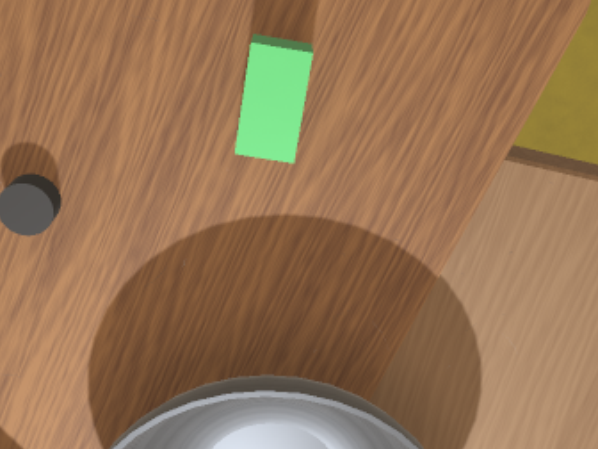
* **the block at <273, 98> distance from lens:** 352 mm
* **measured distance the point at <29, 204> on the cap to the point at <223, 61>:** 113 mm
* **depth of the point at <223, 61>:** 367 mm
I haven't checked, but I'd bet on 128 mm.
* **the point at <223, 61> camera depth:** 367 mm
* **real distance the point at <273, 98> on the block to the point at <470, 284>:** 145 mm
